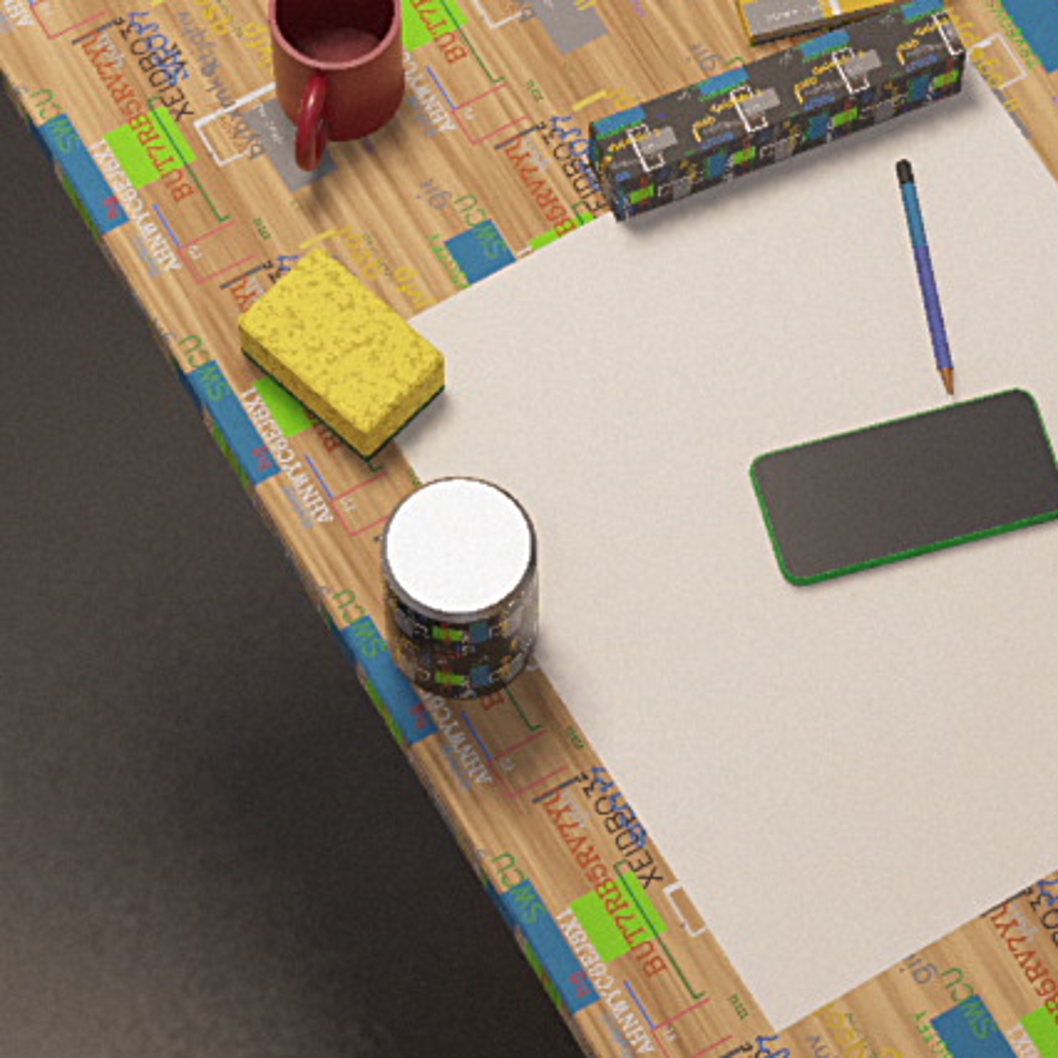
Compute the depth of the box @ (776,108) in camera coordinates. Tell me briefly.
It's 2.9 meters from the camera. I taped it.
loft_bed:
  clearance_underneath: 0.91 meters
The camera is separated from the box @ (776,108) by 2.9 meters.
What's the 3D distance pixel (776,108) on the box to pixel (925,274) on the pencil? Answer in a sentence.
The 3D distance between pixel (776,108) on the box and pixel (925,274) on the pencil comes to 0.11 meters.
